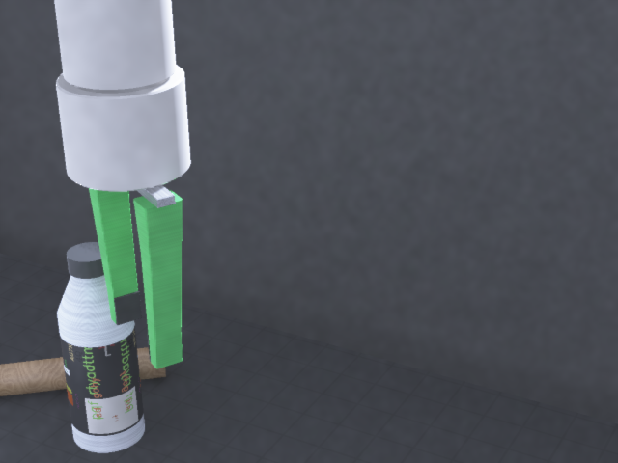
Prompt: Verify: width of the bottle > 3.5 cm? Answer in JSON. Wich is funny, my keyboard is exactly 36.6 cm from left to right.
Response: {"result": true}

